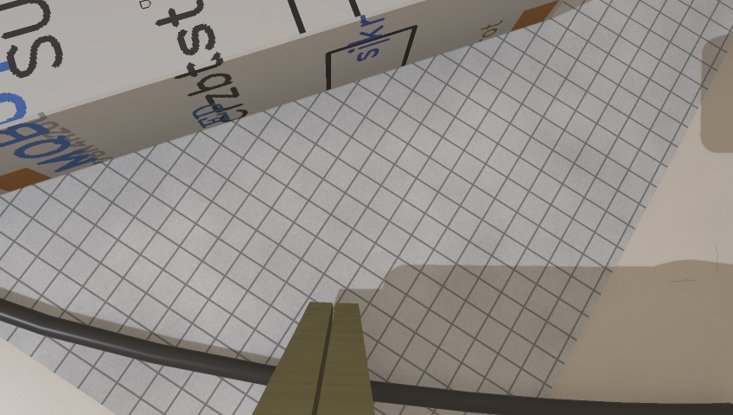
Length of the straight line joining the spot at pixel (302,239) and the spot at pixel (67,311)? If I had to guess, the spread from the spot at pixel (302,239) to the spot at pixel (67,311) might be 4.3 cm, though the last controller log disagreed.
roughly 7.7 cm
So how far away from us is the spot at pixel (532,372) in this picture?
roughly 16.2 cm
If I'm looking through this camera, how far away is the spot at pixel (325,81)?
roughly 16.6 cm
